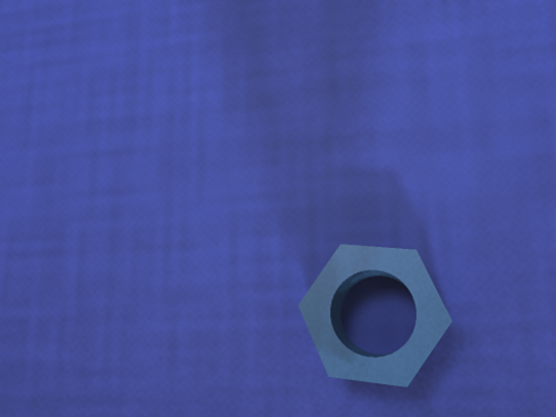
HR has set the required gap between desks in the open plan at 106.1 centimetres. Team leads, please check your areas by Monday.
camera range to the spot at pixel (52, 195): 19 centimetres
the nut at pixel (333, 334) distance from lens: 14.2 centimetres
